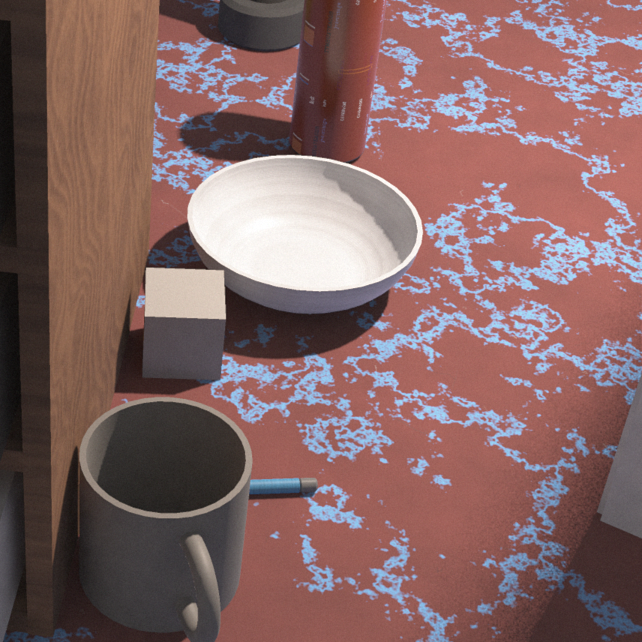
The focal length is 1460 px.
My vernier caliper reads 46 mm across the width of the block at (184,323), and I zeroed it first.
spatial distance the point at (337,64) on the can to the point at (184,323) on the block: 260 mm
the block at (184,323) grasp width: 46 mm
